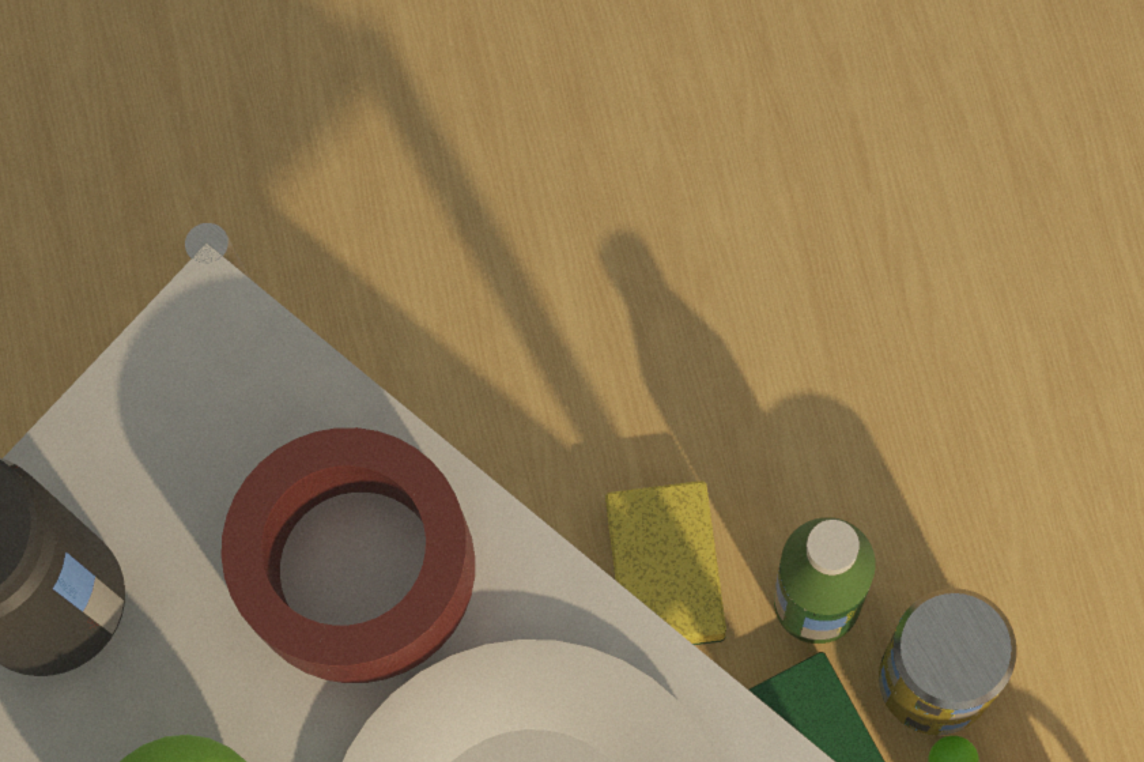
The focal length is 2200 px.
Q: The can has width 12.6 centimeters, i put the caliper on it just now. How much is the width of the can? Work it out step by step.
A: Real size = 12.6 cm (from the question)
Answer: 12.6 cm
